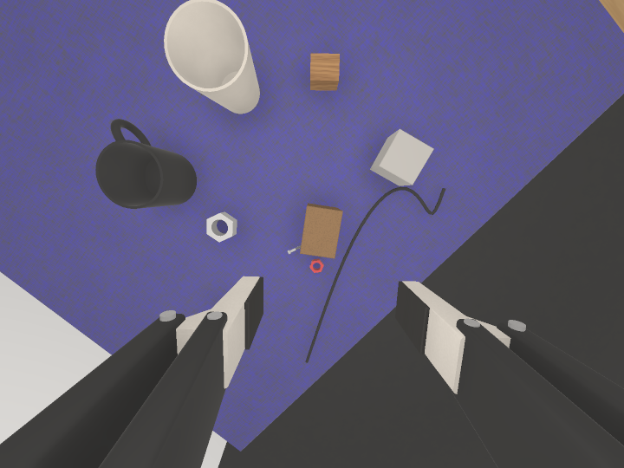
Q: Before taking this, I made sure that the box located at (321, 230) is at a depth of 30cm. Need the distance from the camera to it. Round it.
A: Seen from the camera, the box located at (321, 230) lies at a depth of 30cm.
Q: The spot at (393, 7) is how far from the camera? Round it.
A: The spot at (393, 7) has a depth from the camera of 32cm.
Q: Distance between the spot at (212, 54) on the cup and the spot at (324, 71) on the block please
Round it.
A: As the crow flies, the spot at (212, 54) on the cup to the spot at (324, 71) on the block is 14cm.
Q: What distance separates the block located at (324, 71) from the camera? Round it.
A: The block located at (324, 71) has a depth from the camera of 31cm.
